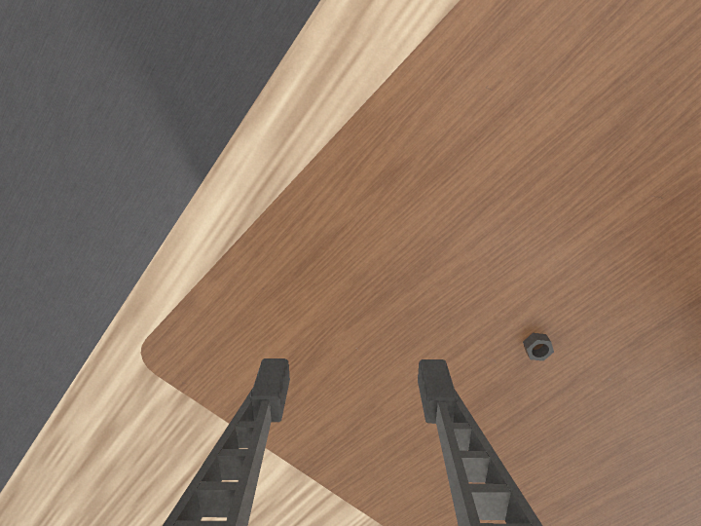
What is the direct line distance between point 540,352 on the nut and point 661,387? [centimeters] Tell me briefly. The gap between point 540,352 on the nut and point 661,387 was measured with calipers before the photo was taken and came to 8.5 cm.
8.5 cm, going by the figure you gave.
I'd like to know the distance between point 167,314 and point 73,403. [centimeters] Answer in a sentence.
It comes to 10.2 cm.
